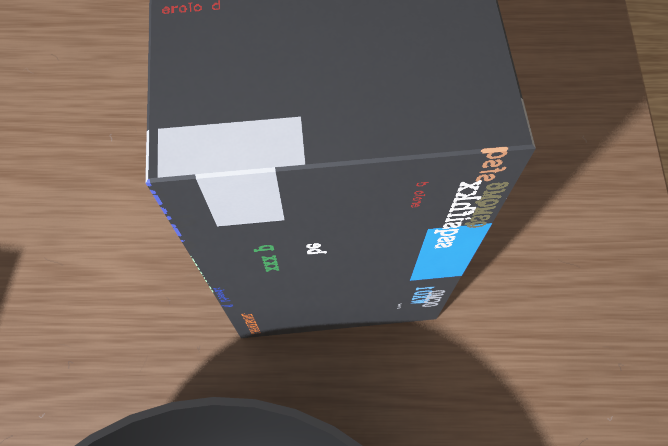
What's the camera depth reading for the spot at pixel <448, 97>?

Roughly 15.8 cm.

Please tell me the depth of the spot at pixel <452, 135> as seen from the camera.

15.4 cm.

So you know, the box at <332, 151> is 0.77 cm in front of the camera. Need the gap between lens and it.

That 0.77 cm doesn't fit this picture. I'd estimate 15.2 cm.

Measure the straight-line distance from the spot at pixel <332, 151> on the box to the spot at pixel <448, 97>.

It comes to 3.3 cm.

